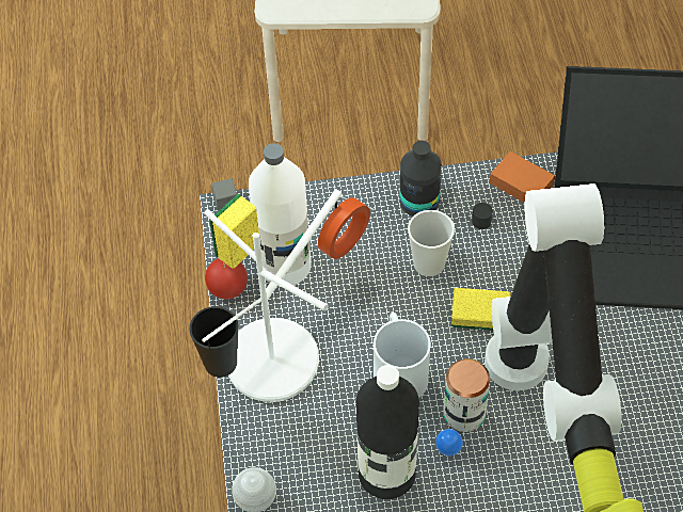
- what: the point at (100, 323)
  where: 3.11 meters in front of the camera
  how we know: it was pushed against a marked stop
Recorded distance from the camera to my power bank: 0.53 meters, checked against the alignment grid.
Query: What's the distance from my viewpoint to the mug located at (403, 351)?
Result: 2.06 meters.
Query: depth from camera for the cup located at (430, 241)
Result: 2.16 meters.
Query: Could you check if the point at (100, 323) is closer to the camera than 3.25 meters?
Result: Yes
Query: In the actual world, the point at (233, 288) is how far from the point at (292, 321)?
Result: Straight line: 0.1 meters.
